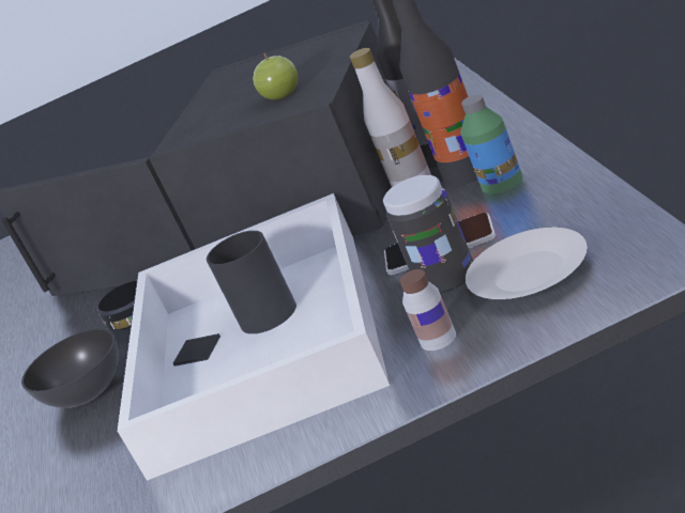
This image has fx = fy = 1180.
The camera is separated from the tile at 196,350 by 1.6 meters.
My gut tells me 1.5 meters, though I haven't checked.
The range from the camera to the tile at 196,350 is 1.6 meters.
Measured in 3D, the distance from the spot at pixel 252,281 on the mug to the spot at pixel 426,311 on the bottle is 0.3 meters.
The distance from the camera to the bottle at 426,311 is 1.3 meters.
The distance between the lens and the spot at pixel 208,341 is 1.6 meters.
